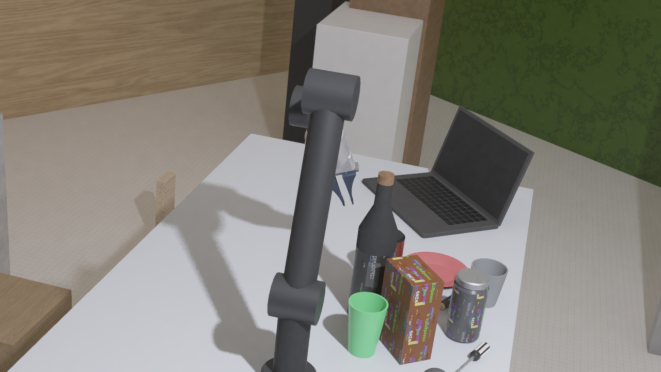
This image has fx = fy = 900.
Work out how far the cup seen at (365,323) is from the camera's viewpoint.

5.2 feet

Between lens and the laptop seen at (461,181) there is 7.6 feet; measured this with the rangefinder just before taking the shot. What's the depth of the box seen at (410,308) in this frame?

5.2 feet

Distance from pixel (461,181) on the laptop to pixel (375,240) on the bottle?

2.3 feet

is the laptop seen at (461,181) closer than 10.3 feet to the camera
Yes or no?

yes

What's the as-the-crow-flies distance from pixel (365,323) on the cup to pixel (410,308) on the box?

0.3 feet

